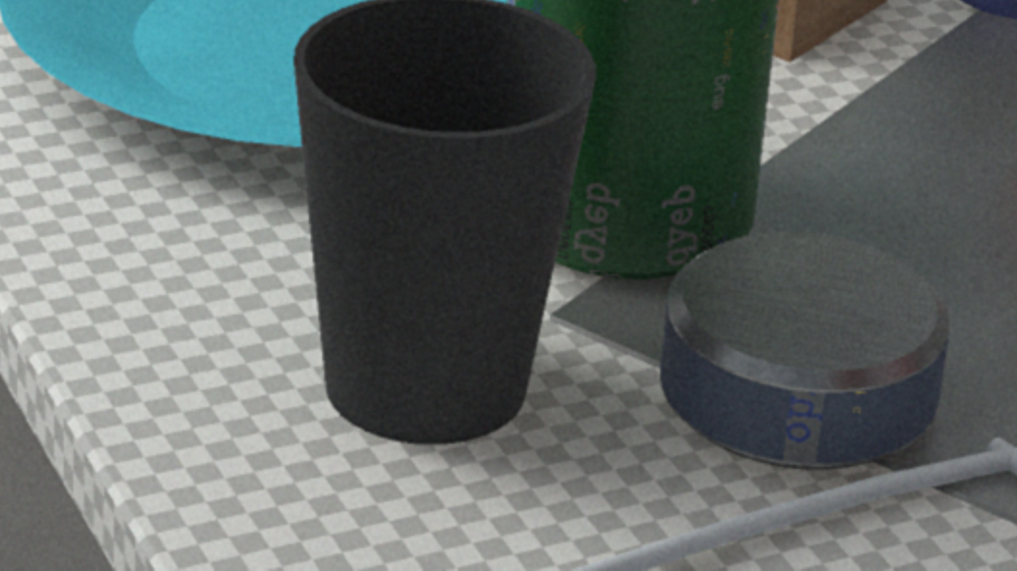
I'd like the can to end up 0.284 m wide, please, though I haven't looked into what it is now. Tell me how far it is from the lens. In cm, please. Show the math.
True span ≈ 8.2 cm
Opposite edges: (664, 335), (943, 366)
Apparent span = √((943 − 664)² + (366 − 335)²) = 281 px
Focal length ≈ 3360 px
Depth = focal length × true span ÷ apparent span = 3360 × 8.2 ÷ 281 = 98.0 cm
